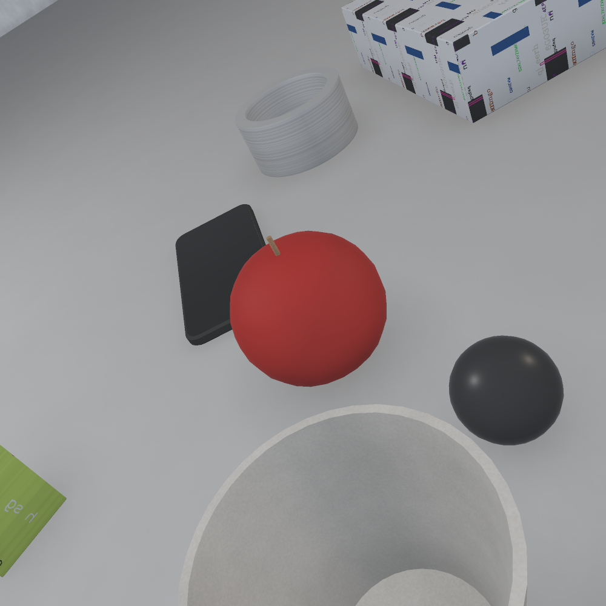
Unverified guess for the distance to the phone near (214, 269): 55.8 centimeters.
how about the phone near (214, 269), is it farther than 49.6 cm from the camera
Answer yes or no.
No

